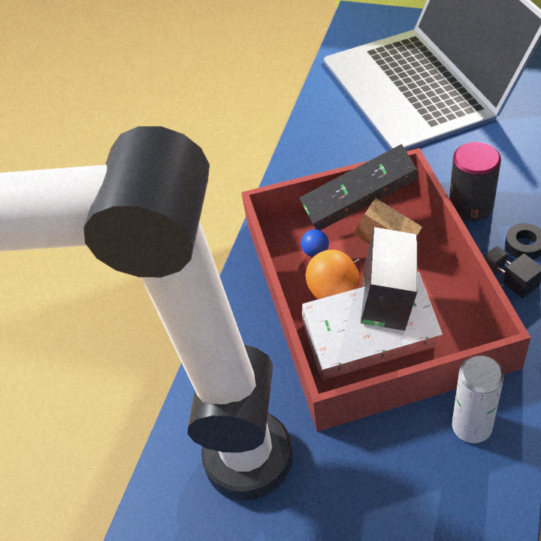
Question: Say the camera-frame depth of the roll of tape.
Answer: 1236 millimetres

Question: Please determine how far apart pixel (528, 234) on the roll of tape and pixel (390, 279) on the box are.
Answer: 326 millimetres

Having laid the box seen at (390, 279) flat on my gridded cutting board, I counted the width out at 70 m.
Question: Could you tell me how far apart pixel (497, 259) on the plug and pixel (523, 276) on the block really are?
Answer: 56 millimetres

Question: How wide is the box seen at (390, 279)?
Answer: That 70 m doesn't fit this picture. I'd estimate 70 millimetres.

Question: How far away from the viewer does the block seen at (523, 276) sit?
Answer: 1145 millimetres

